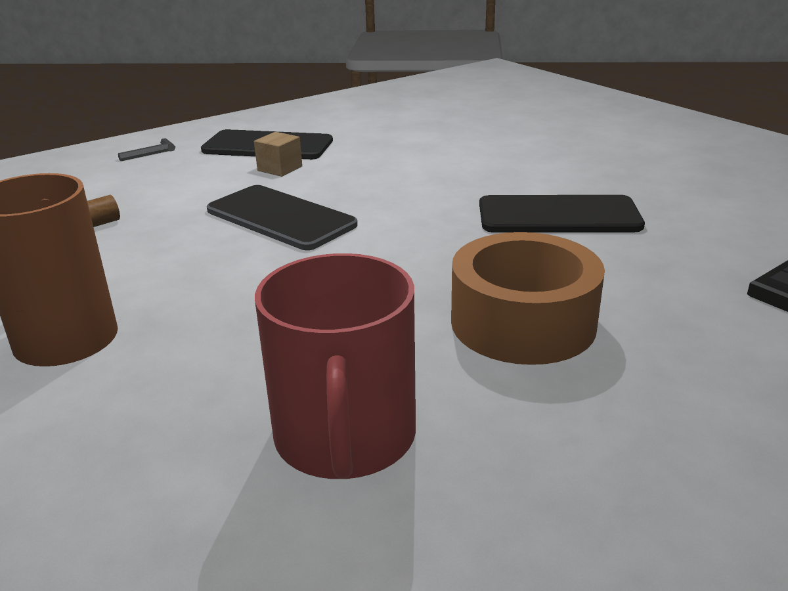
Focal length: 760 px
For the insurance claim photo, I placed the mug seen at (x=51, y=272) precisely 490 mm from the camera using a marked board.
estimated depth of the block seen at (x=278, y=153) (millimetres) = 803
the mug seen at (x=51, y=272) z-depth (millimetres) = 490
